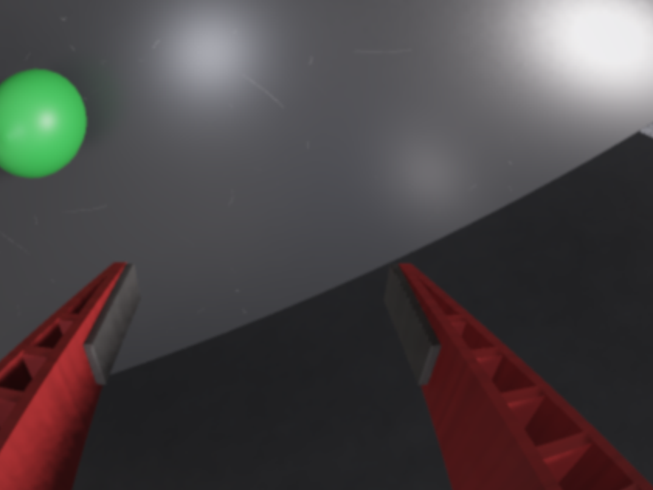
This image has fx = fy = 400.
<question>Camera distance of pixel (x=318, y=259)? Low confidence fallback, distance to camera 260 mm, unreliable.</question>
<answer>About 300 mm</answer>
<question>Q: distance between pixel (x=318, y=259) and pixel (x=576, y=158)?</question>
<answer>About 235 mm</answer>
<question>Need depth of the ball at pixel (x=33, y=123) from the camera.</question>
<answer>About 161 mm</answer>
